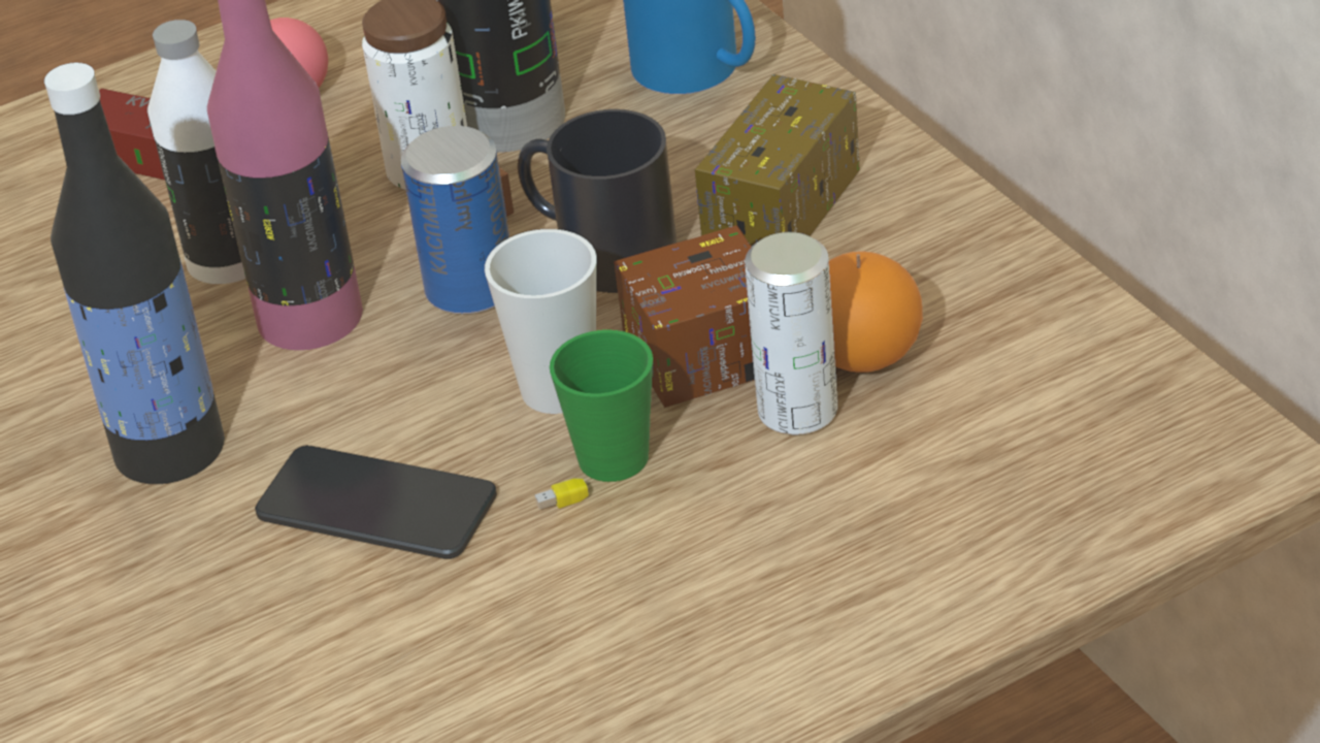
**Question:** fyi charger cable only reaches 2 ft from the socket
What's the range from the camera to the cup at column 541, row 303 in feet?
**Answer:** That's 5.9 ft.

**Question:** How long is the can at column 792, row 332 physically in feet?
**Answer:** About 0.5 ft, I think.

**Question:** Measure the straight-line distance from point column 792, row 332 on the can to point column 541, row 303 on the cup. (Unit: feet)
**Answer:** The distance is about 0.5 ft.

